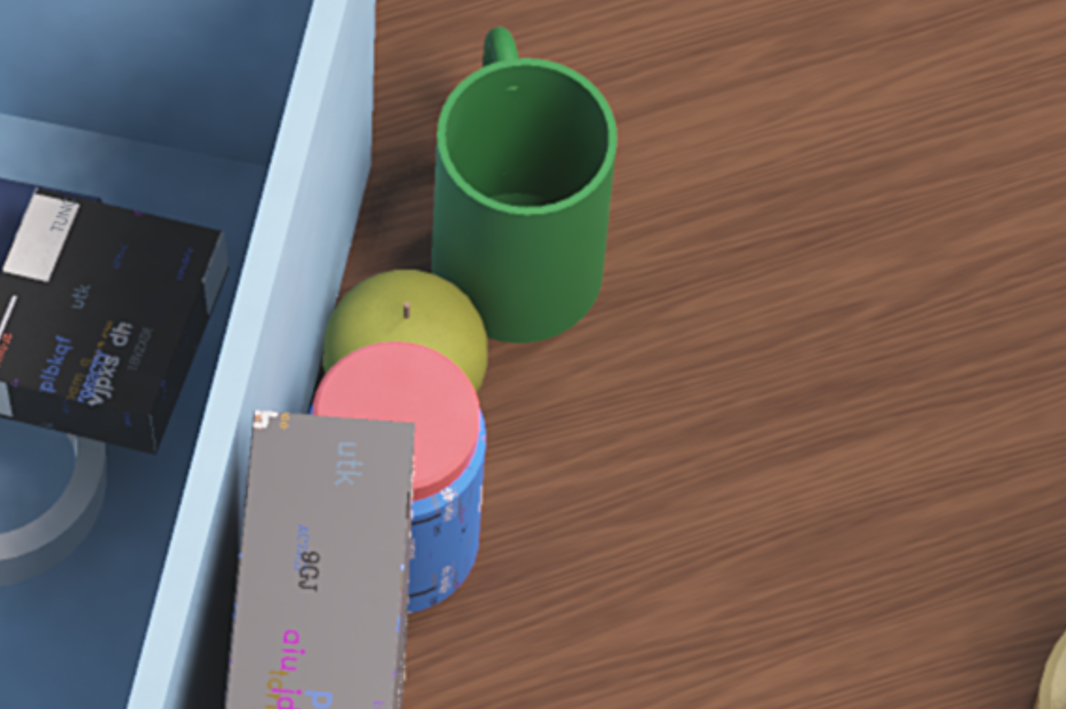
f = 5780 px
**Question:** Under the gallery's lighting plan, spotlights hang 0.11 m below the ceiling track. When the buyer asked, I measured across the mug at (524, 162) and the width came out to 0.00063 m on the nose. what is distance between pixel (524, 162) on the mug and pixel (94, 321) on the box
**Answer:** Roughly 0.2 m.

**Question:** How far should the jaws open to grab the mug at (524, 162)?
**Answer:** I think there's been a mix-up: it looks like 0.07 m, not 0.00063 m.

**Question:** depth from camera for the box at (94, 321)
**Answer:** Roughly 2.26 m.

